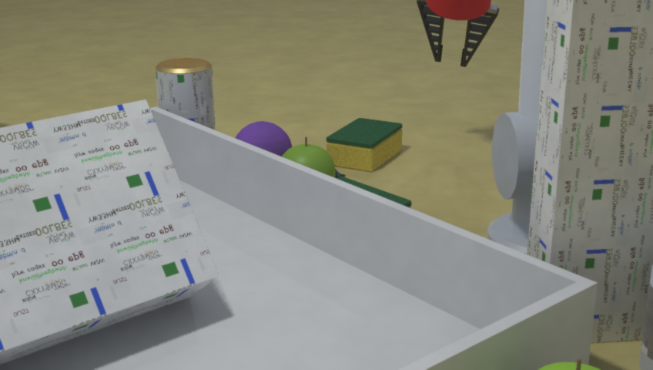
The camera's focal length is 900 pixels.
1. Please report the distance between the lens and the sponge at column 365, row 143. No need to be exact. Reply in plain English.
Close to 41 inches.
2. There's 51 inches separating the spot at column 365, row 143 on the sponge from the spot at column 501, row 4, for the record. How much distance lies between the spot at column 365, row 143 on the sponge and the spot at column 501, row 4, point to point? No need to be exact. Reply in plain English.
It comes to 51 inches.
